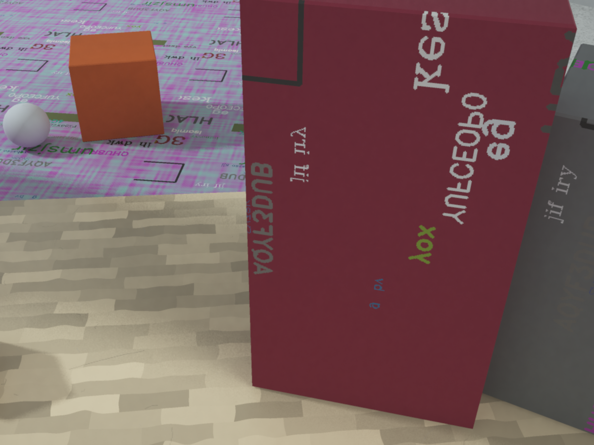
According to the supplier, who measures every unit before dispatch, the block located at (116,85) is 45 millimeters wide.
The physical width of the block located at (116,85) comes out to 45 millimeters.
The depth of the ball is 359 millimeters.
